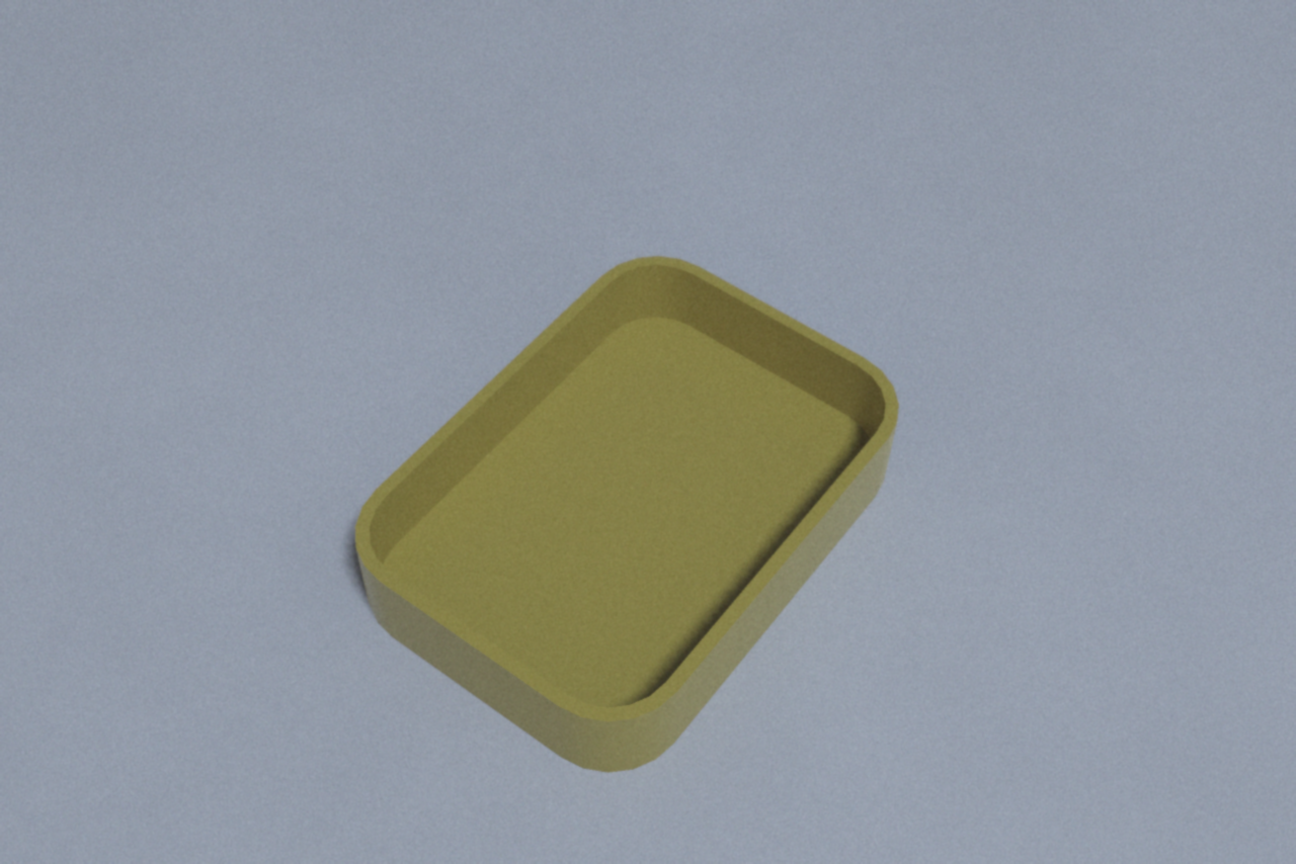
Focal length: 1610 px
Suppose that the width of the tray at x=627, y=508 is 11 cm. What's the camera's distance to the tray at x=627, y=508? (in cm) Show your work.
Actual size: about 11.0 cm (from the question)
Edge pixels: (466, 688), (776, 308)
Size in the image = sqrt((776 - 466)^2 + (688 - 308)^2) = 490 px
Distance from the camera = focal length * actual size / size in the image = 1610 * 11.0 / 490 = 36.1 cm
